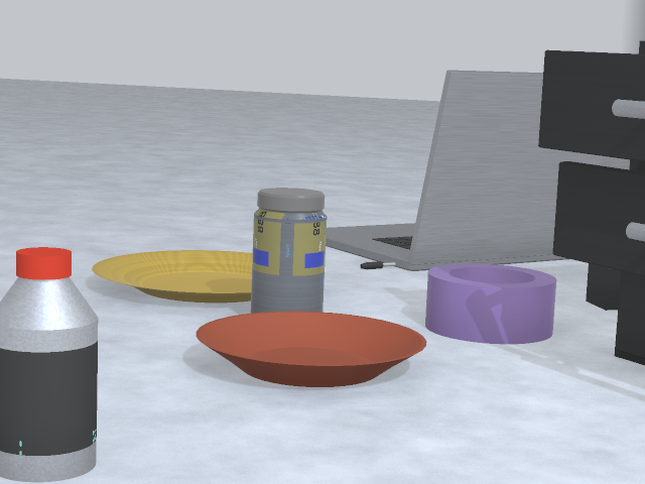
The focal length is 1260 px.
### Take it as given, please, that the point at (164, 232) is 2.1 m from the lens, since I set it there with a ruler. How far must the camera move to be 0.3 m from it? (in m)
1.8 m.

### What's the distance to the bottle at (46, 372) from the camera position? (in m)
Approx. 0.909 m.

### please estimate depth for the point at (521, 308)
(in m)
Approx. 1.408 m.

